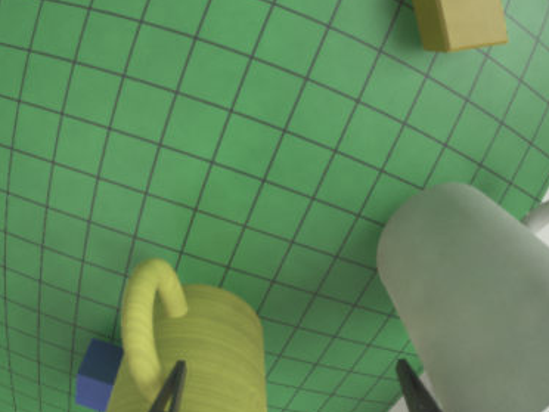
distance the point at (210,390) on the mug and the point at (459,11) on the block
16 cm
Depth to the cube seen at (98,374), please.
17 cm
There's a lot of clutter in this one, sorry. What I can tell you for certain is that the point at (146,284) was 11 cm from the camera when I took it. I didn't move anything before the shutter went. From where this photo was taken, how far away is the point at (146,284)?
11 cm
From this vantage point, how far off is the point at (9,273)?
16 cm
